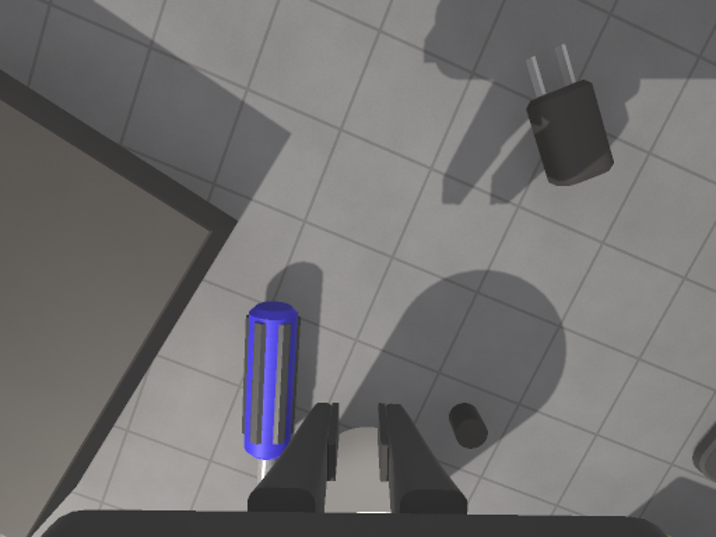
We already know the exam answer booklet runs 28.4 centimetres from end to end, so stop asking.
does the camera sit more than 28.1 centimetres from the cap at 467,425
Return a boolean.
False
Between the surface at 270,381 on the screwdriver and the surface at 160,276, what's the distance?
6.6 centimetres.
